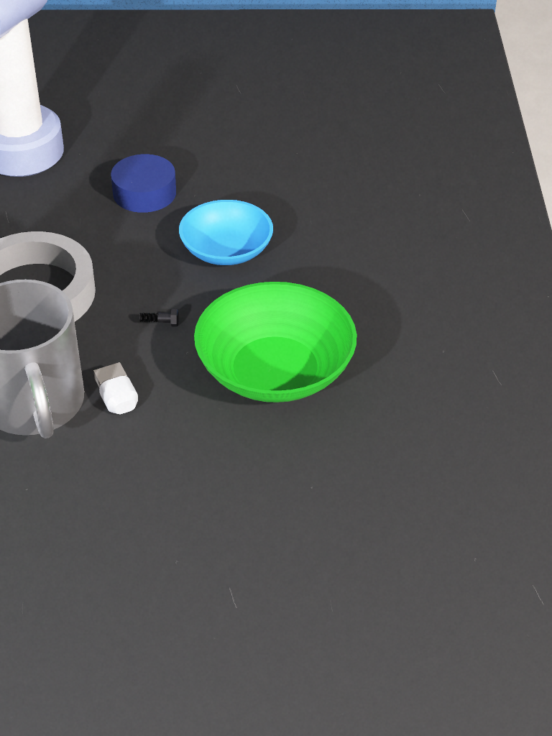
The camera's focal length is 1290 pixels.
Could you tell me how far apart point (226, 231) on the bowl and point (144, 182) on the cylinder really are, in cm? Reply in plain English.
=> Straight line: 8.8 cm.
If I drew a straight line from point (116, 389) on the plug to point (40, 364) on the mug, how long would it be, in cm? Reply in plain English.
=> Roughly 7.4 cm in a straight line.
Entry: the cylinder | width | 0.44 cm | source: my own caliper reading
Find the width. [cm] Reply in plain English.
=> I think there's been a mix-up: it looks like 5.6 cm, not 0.44 cm.
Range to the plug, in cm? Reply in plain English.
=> Around 96.2 cm.
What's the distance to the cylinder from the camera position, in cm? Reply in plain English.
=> 113.5 cm, roughly.
